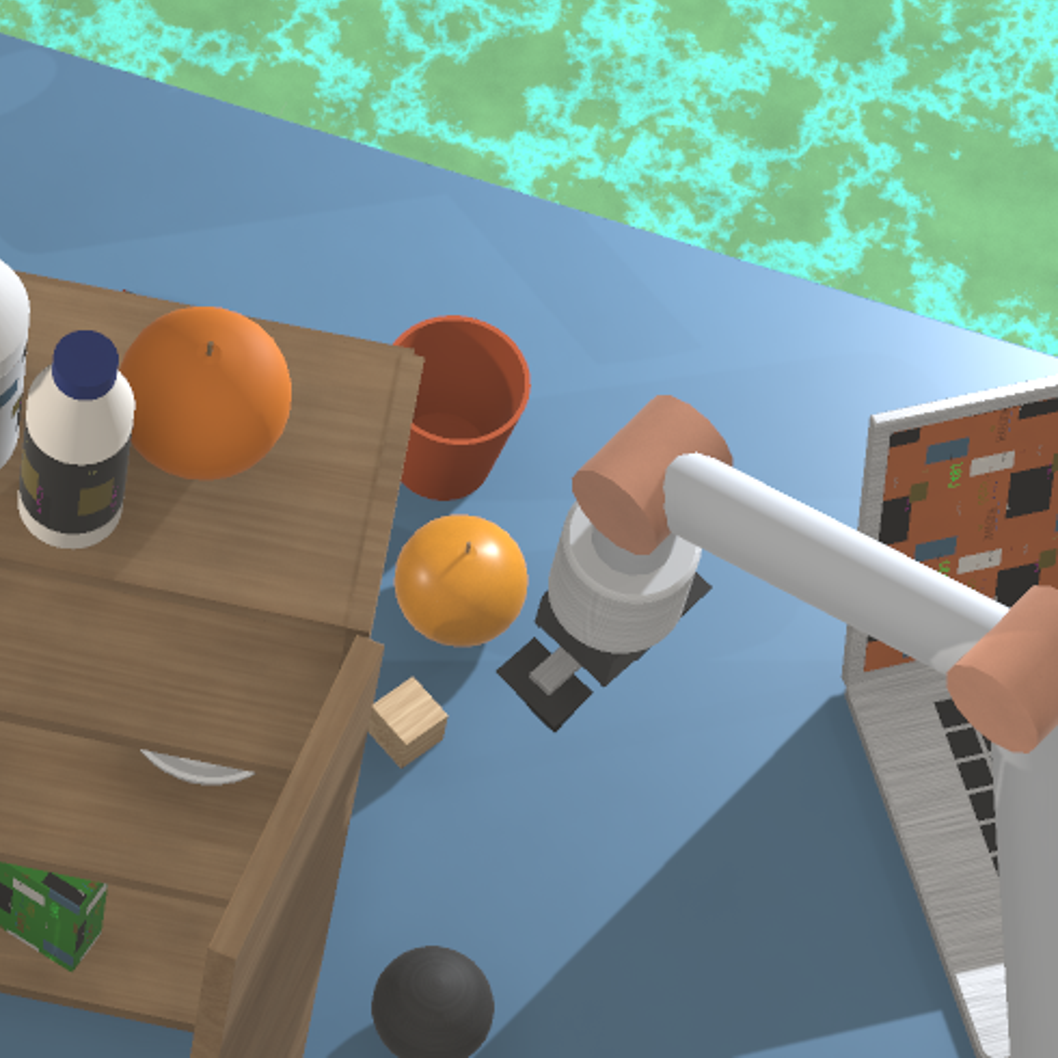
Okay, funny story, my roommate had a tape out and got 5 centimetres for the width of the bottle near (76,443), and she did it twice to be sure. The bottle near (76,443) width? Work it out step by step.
True size ≈ 5.0 cm (given)
No estimate is needed, so the answer is 5.0 cm.
